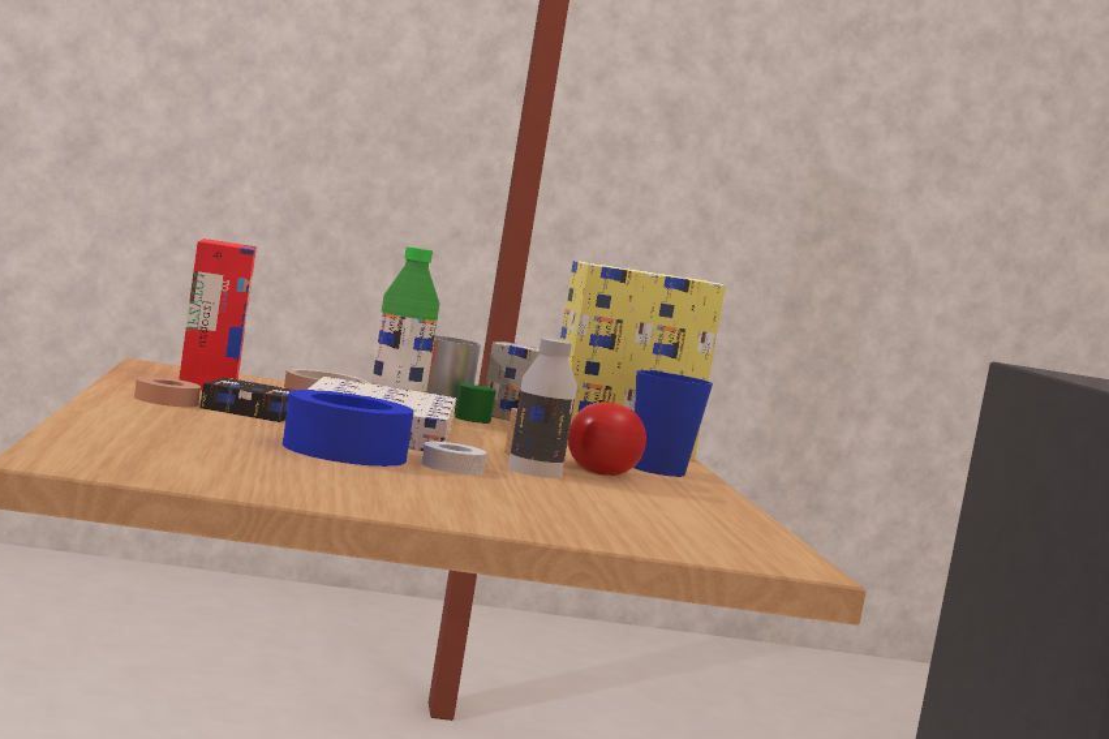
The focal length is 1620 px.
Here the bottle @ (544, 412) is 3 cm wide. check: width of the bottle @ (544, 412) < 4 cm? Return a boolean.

true

